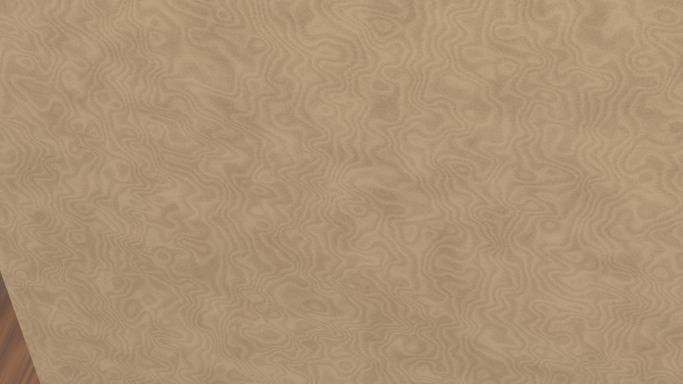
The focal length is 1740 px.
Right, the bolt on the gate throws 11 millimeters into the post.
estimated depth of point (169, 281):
671 millimeters
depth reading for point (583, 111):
538 millimeters
